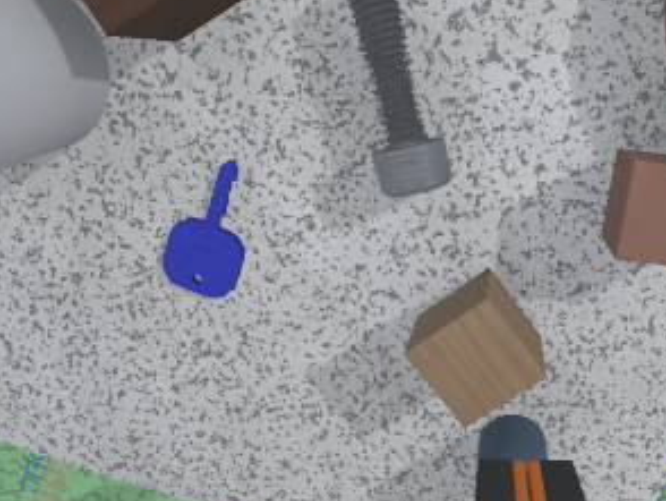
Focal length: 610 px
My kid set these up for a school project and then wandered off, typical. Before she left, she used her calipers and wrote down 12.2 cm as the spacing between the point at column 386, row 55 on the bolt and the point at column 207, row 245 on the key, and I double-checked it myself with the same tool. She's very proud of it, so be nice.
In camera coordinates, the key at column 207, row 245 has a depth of 30.1 cm.
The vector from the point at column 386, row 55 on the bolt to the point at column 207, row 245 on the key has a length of 12.2 cm.
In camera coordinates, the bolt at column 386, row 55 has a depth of 23.7 cm.
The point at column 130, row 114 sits 29.7 cm from the camera.
